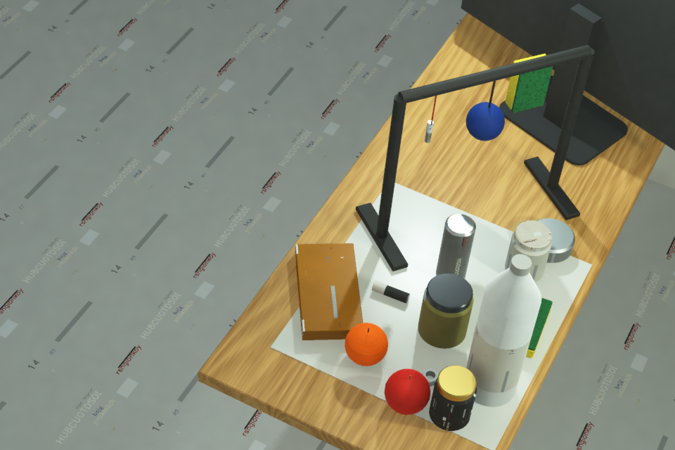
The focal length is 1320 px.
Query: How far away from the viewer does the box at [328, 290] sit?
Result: About 2.26 m from the camera.
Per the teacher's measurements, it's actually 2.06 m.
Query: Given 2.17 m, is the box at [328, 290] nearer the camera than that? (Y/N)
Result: Y
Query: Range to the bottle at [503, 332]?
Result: Depth: 1.83 m.
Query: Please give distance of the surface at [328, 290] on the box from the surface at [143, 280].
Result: It comes to 1.14 m.
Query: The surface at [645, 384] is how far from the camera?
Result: It's 3.01 m away.
